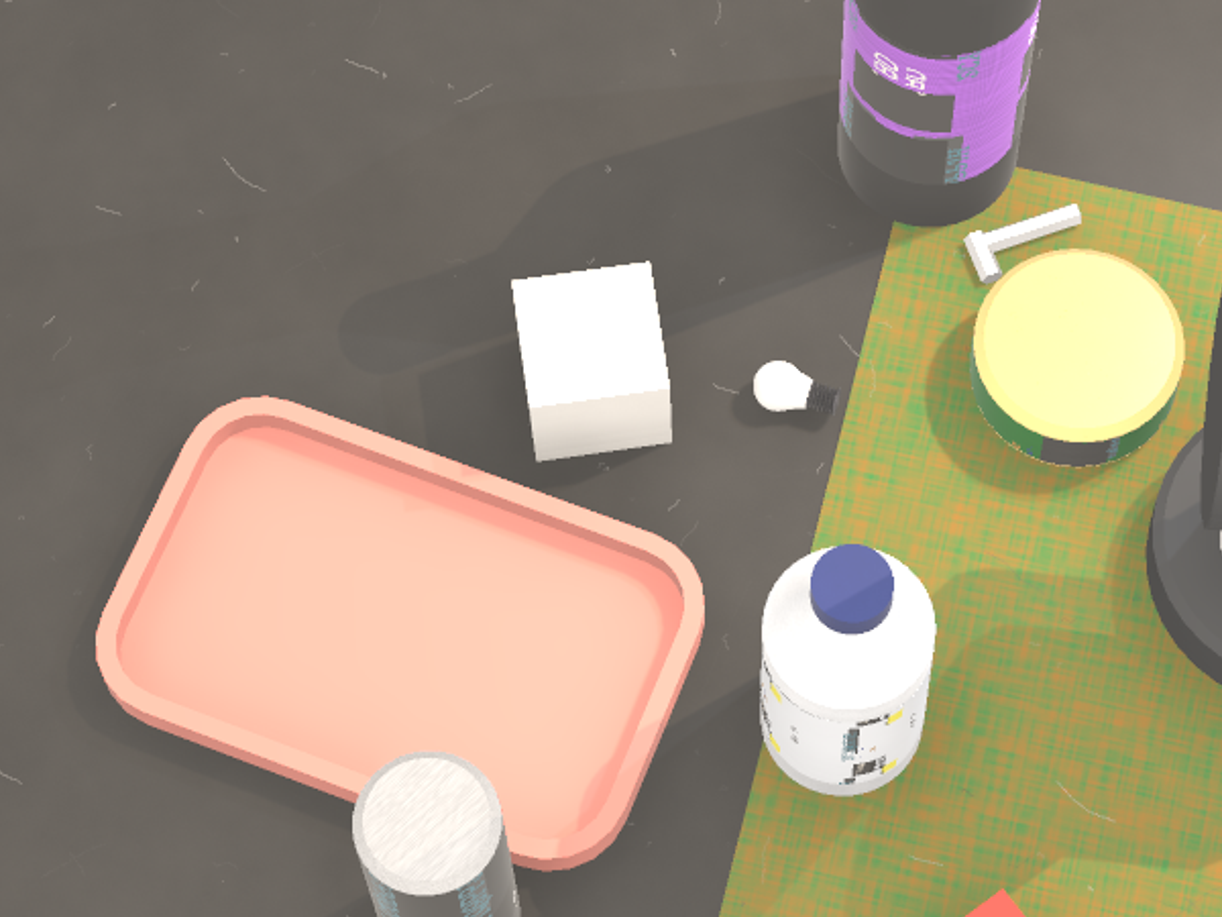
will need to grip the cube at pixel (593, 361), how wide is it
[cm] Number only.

6

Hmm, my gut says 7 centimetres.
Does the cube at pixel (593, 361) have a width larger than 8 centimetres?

No

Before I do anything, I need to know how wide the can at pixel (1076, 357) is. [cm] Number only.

8

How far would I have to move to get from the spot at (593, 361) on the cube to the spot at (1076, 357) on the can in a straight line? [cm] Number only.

19

